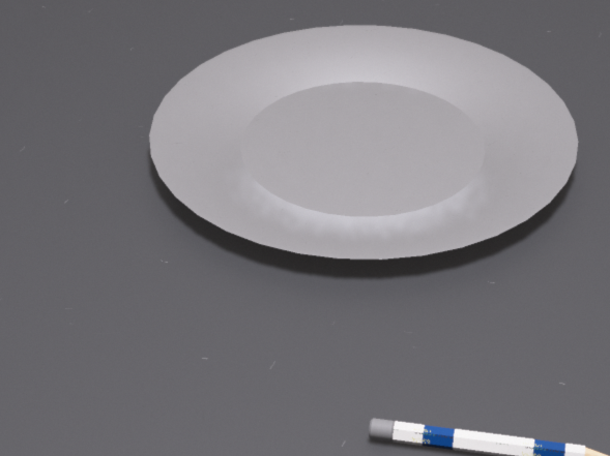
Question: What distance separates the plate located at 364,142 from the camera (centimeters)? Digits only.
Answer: 90.9

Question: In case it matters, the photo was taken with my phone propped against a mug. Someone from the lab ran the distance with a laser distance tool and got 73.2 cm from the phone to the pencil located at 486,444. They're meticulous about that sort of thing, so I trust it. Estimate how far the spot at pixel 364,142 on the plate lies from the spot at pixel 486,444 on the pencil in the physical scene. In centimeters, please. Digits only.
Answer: 28.9

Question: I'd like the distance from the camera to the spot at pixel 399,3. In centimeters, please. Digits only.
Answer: 112.7

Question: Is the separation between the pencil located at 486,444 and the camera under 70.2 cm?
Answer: No

